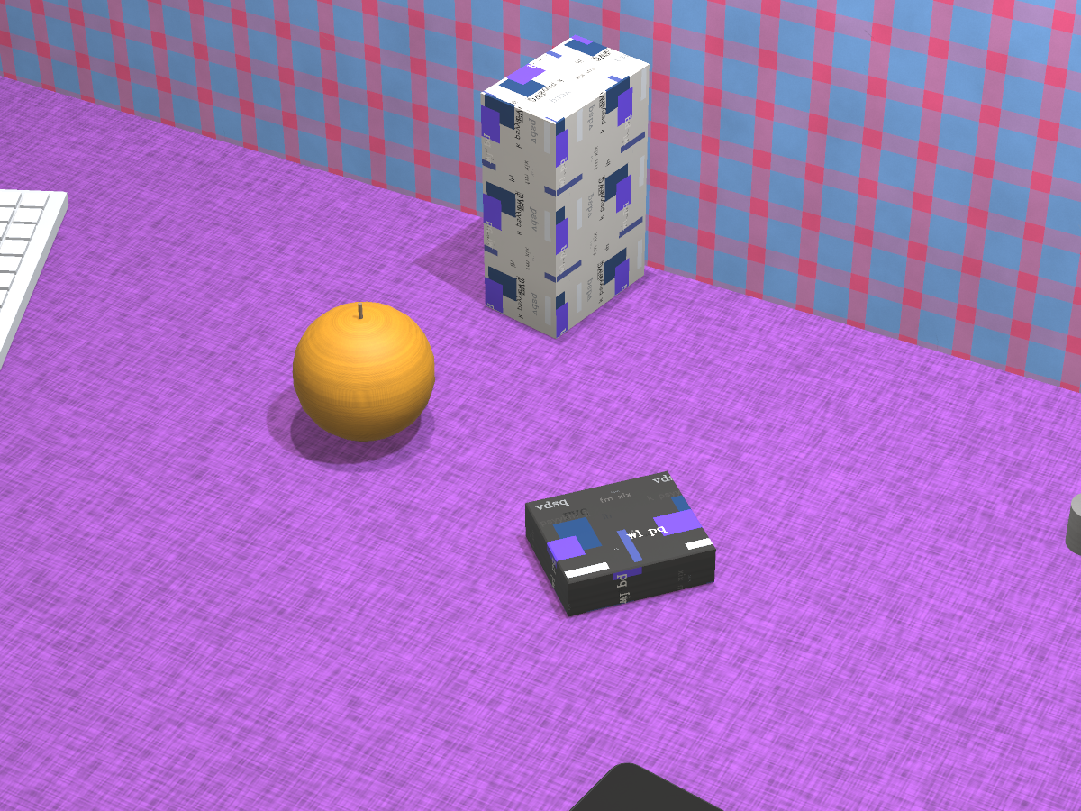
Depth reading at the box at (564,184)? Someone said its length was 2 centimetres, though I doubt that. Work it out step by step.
Physical span ≈ 18.3 cm
Edges: (558, 336), (565, 41)
Span in pixels = sqrt((565 - 558)^2 + (336 - 41)^2) = 295 px
Focal length ≈ 2480 px
Distance = focal length * physical span / span in pixels = 2480 * 18.3 / 295 = 153.8 cm
